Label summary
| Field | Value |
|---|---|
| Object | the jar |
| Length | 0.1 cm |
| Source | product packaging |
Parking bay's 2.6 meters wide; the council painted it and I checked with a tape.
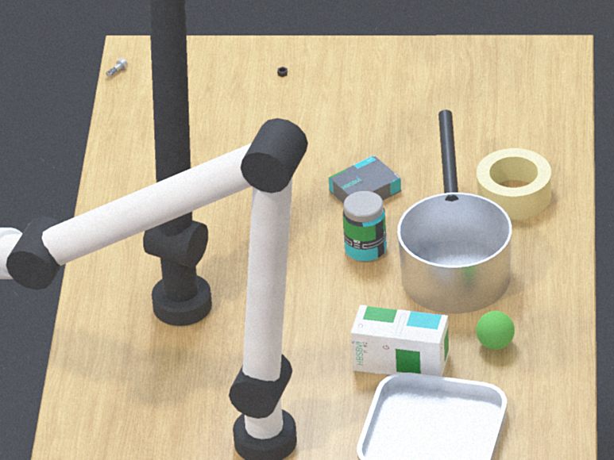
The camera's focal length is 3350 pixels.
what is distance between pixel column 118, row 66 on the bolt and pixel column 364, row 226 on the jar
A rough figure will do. 0.6 meters
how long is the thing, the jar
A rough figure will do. I think there's been a mix-up: it looks like 0.1 meters, not 0.1 cm.
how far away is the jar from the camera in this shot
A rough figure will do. 5 meters
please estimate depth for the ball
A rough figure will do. 4.9 meters
